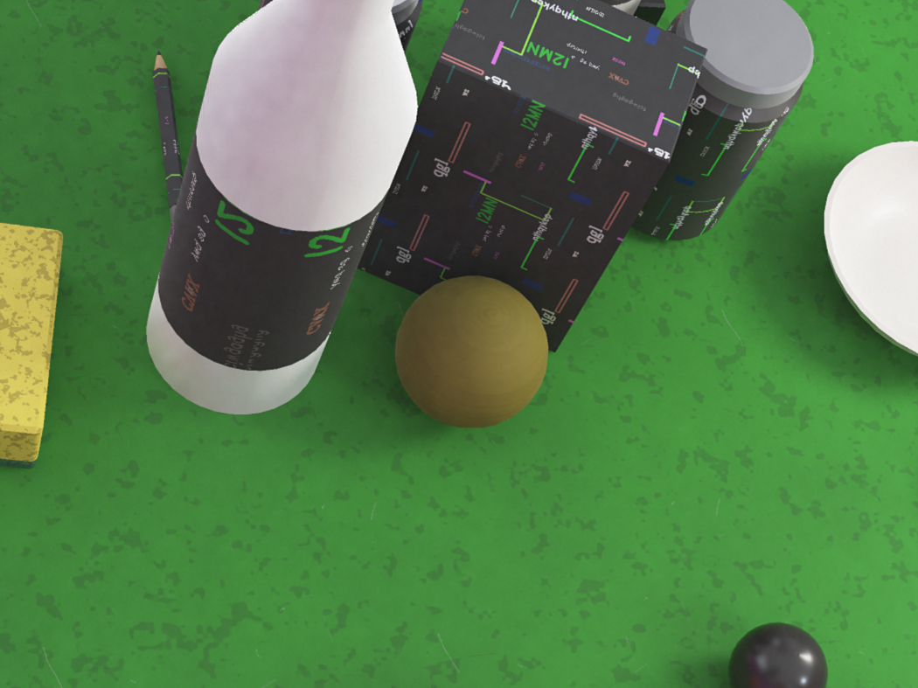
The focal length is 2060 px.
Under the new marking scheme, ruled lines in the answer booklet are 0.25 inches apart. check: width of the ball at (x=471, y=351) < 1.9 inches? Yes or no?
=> No.
